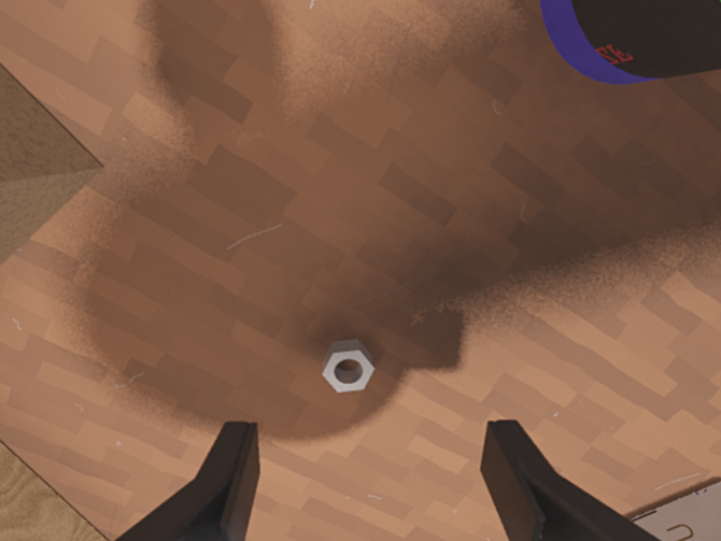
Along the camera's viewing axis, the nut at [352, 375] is 14.8 centimeters out.
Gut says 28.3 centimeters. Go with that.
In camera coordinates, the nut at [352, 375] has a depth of 14.8 centimeters.
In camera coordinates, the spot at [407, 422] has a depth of 16.1 centimeters.
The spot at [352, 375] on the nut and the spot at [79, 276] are 10 centimeters apart.
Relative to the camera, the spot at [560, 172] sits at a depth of 13.3 centimeters.
